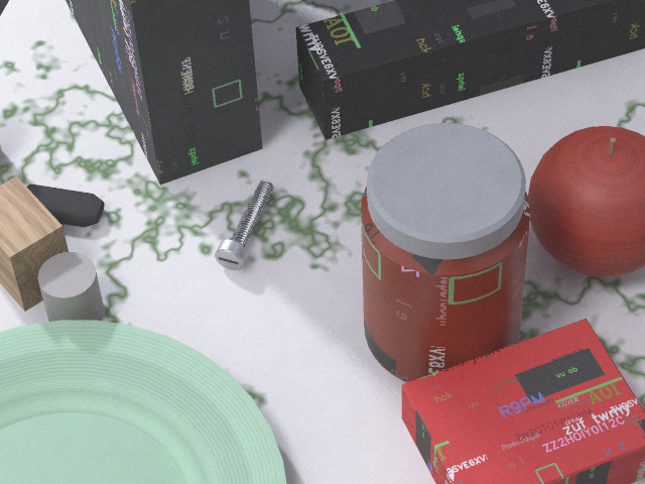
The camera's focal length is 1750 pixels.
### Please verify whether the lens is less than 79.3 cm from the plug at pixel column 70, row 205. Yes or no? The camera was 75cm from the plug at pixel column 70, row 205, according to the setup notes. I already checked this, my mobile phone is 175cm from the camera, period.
yes

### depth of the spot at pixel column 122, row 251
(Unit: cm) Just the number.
74.3

